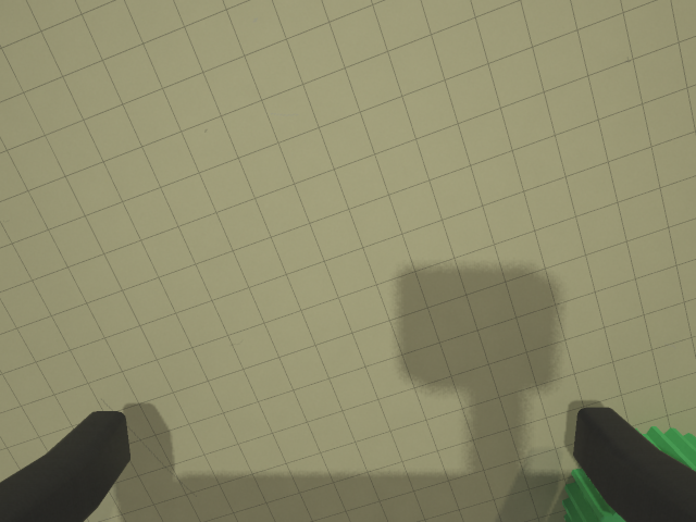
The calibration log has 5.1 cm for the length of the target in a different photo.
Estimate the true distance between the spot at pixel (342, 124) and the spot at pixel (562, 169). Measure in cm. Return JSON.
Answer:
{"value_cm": 5.2}
